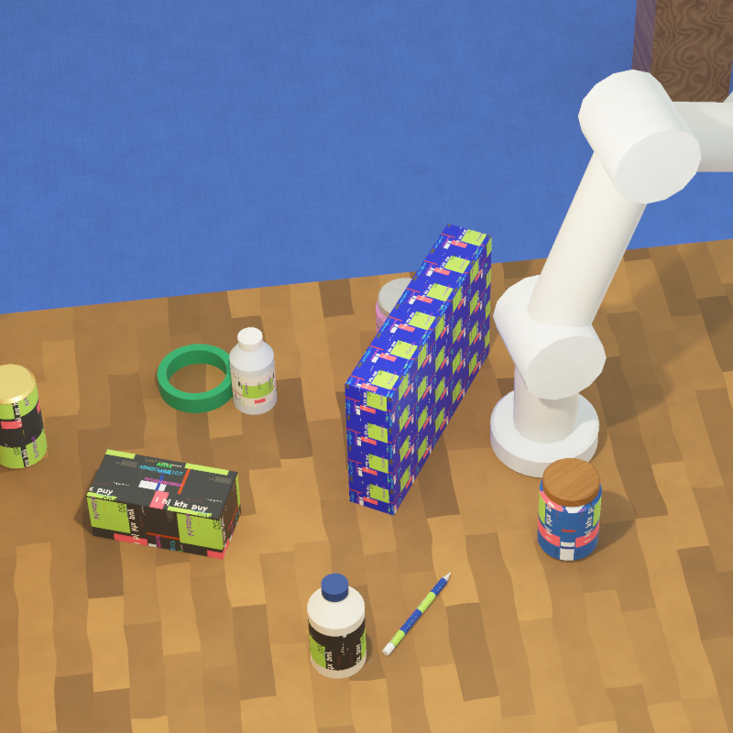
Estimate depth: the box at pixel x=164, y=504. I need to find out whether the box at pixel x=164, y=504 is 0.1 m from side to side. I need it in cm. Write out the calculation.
True size: about 10.1 cm
Opposite edges: (156, 546), (171, 461)
Apparent size = sqrt((171 - 156)^2 + (546 - 461)^2) = 86 px
Focal length: about 2260 px
Distance from the camera = focal length * true size / apparent size = 2260 * 10.1 / 86 = 265.4 cm
